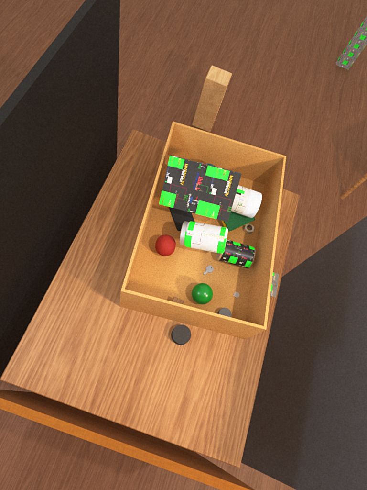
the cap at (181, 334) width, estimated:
6 centimetres
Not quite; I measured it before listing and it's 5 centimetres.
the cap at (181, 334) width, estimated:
5 centimetres
